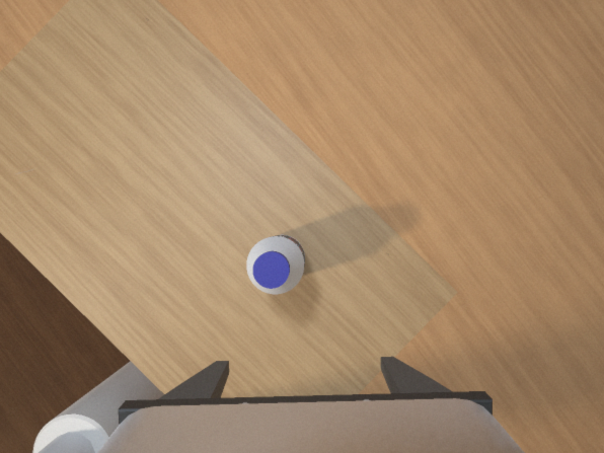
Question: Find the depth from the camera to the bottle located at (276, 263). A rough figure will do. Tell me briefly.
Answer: About 34 centimeters.

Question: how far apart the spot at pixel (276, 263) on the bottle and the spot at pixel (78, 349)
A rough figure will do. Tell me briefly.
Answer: About 77 centimeters apart.

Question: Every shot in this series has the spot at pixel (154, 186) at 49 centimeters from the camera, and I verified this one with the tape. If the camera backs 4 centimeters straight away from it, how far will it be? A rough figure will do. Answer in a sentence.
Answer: It works out to 53 centimeters.

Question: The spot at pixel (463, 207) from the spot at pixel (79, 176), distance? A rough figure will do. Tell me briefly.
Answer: Straight line: 45 centimeters.

